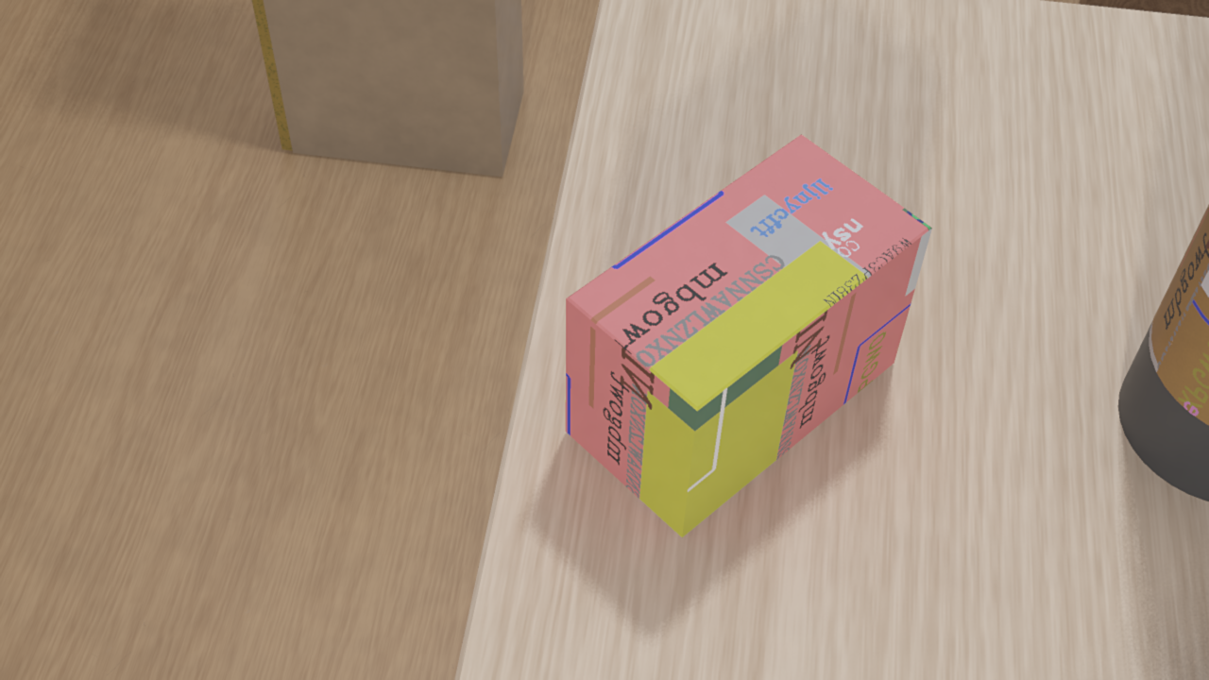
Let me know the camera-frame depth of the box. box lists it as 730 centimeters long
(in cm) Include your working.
730 centimeters can't be right, so I'll go by the picture.
Physical size ≈ 14.4 cm
Edge pixels: (585, 449), (890, 198)
Size in pixels = √((890 − 585)² + (449 − 198)²) = 395 px
Focal length ≈ 1540 px
Distance = focal length × physical size ÷ size in pixels = 1540 × 14.4 ÷ 395 = 56.1 cm
